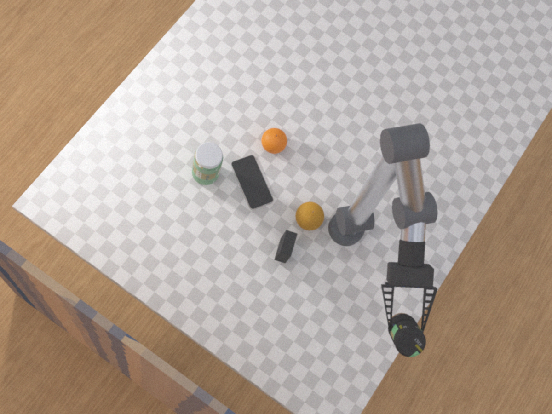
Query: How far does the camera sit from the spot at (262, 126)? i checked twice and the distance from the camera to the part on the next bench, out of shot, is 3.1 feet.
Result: roughly 7.3 feet
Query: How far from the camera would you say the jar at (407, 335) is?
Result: roughly 5.8 feet
